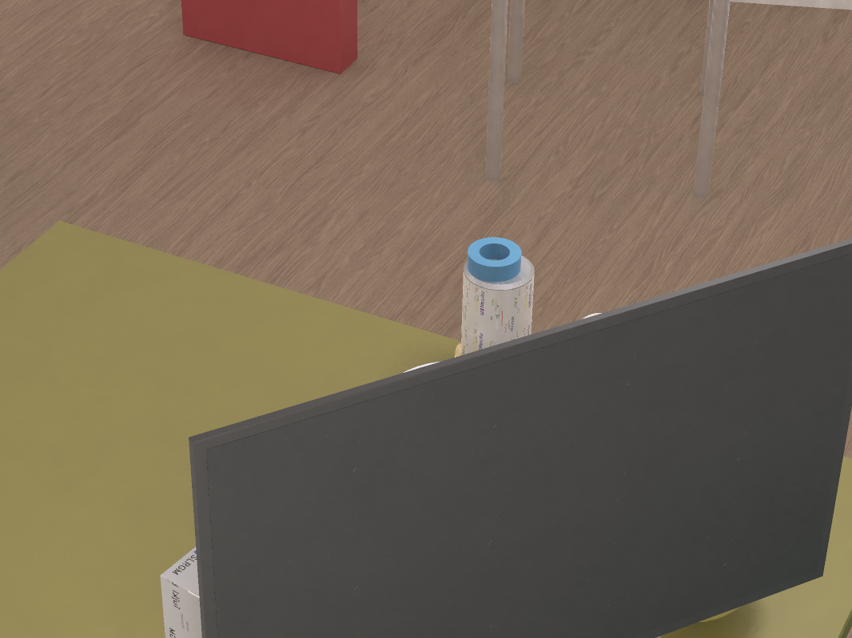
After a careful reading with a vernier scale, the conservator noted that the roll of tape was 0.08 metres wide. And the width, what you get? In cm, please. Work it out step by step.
Physical span ≈ 8.0 cm, as given
There's nothing to calculate: the width is 8.0 cm.
